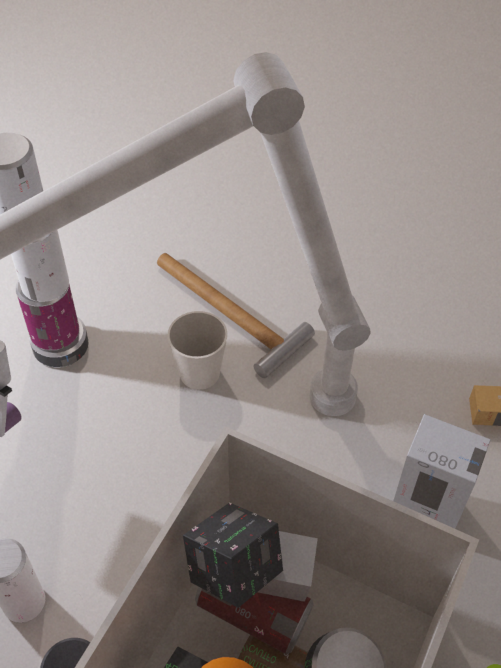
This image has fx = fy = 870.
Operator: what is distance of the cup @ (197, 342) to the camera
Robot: 129.2 centimetres
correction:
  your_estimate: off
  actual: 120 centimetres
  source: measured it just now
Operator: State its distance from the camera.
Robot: 120 centimetres
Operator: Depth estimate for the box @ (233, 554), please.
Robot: 79.6 centimetres
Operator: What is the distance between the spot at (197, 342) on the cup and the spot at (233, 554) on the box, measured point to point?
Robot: 45 centimetres
